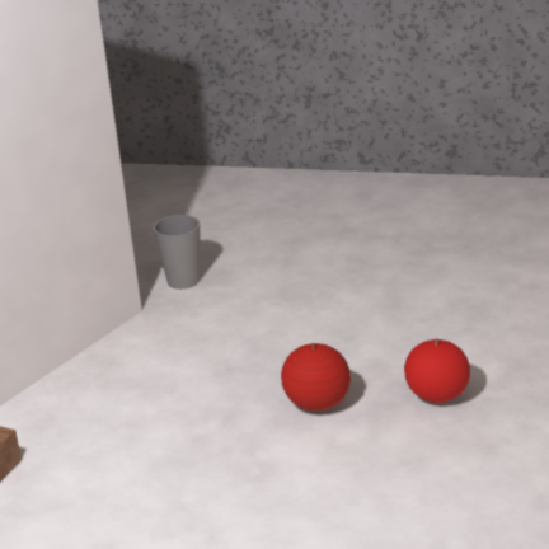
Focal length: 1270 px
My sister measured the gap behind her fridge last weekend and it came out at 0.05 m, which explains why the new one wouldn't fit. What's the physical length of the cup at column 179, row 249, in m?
0.11 m
